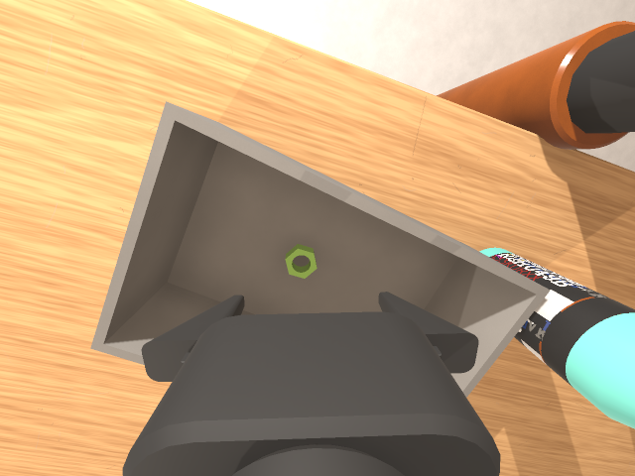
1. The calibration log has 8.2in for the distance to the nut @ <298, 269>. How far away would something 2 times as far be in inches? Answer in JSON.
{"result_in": 16.4}
